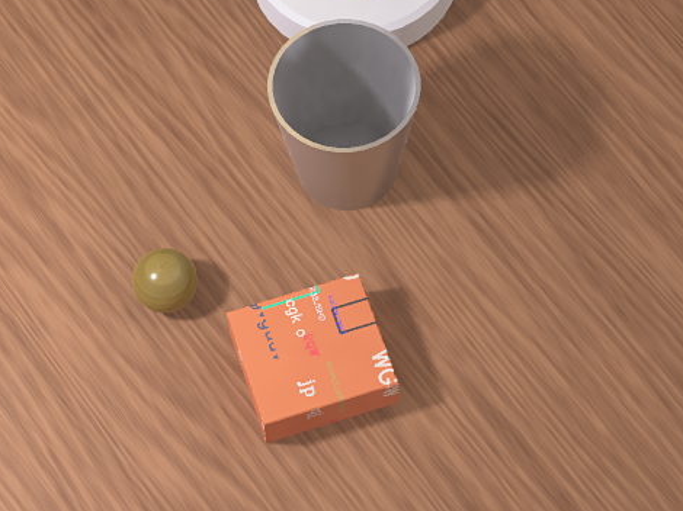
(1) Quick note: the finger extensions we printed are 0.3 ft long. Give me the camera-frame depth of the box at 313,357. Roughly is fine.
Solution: 5 ft.
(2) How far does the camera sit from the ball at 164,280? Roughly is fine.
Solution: 5 ft.
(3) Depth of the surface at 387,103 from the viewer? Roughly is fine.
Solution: 5 ft.
